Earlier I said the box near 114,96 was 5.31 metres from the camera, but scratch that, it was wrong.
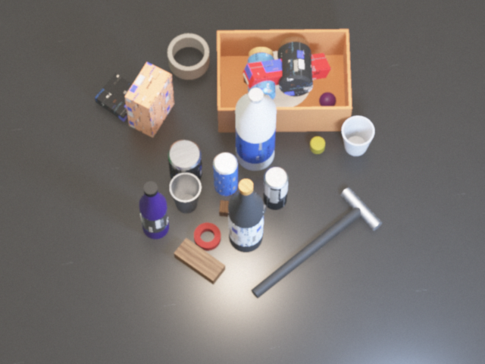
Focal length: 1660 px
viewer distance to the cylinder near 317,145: 3.78 metres
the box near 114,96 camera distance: 3.82 metres
